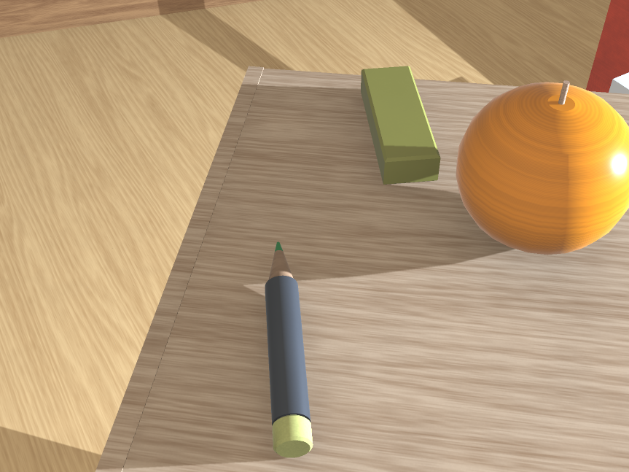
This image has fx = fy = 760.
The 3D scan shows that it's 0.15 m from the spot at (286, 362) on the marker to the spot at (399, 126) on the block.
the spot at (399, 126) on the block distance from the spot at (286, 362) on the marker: 0.15 m.
